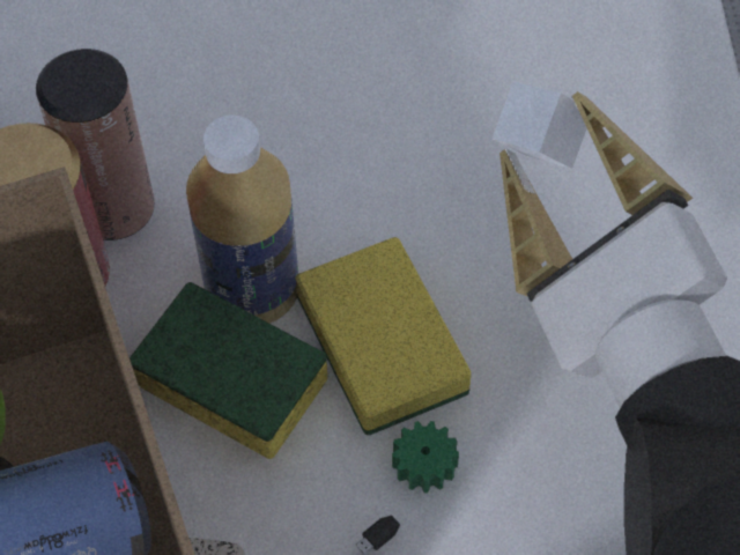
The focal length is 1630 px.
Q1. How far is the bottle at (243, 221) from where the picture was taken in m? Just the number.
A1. 0.91

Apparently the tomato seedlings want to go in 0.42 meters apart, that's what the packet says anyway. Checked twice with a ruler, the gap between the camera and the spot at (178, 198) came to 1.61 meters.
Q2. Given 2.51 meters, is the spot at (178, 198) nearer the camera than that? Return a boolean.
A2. True

